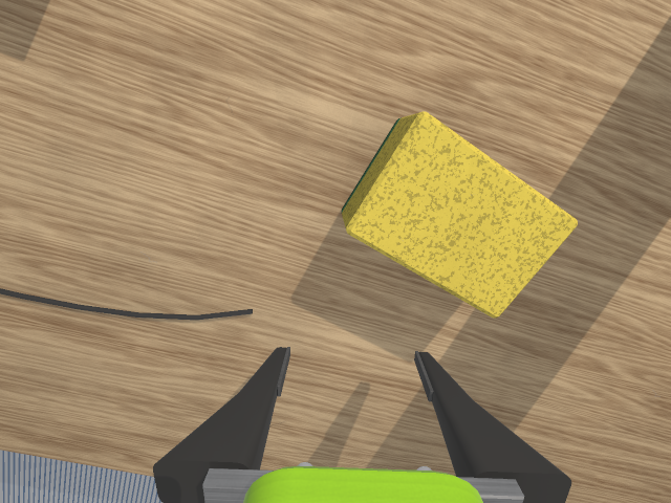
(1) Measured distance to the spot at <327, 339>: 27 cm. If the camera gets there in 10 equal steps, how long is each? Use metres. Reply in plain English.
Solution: That would be 0.027 m.
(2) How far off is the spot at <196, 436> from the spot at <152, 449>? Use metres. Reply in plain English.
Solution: I get 0.22 m.
